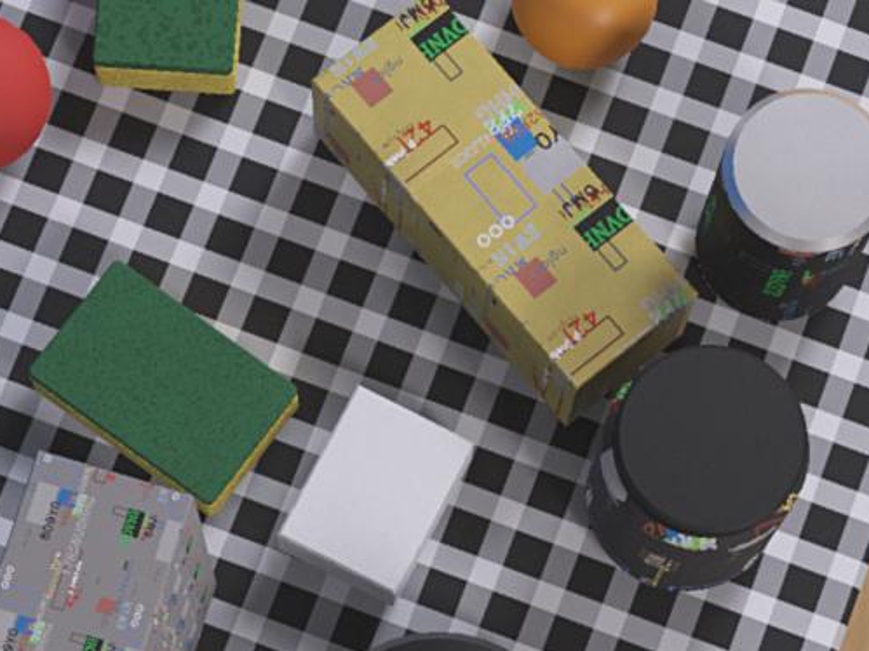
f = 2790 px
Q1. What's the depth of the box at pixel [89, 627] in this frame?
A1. 1075 mm

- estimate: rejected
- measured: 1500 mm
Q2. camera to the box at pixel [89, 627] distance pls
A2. 1500 mm

